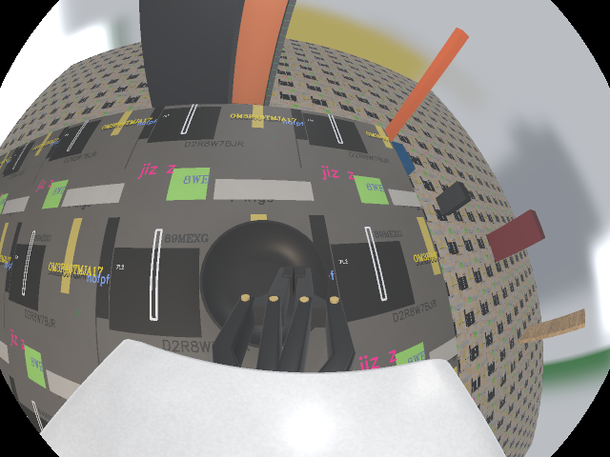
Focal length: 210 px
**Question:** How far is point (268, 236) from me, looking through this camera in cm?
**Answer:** About 23.1 cm.

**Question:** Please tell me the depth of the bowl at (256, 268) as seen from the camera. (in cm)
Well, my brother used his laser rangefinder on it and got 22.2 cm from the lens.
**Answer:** 22.2 cm.

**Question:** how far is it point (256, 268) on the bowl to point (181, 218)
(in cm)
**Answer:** About 11.3 cm.

